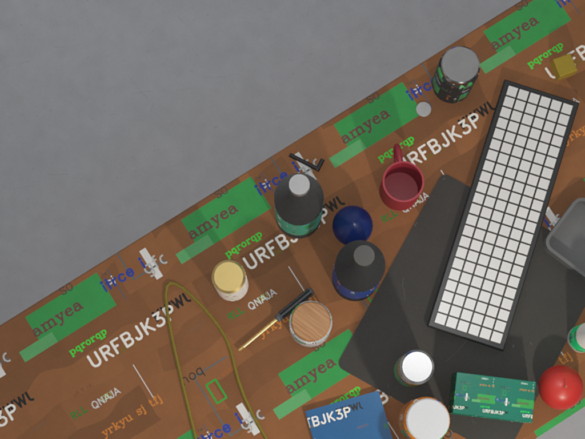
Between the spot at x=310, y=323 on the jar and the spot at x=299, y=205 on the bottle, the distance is 0.7 feet.
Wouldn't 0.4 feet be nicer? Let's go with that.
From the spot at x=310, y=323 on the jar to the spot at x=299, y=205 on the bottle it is 0.7 feet.
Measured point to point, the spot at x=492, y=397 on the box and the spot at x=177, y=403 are 1.7 feet apart.
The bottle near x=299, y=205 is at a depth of 6.8 feet.
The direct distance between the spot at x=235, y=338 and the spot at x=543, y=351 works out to 1.7 feet.
